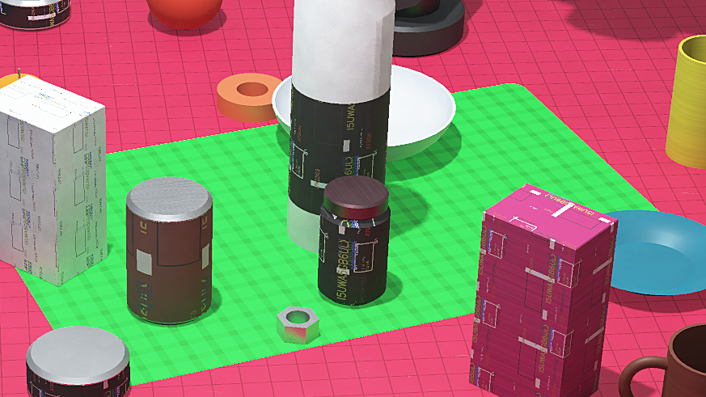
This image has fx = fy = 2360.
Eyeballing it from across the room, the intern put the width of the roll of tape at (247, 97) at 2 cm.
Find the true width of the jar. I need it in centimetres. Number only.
6

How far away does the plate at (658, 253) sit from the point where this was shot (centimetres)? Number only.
216

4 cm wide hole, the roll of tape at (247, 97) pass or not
No.

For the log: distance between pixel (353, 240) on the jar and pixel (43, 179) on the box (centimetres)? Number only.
27

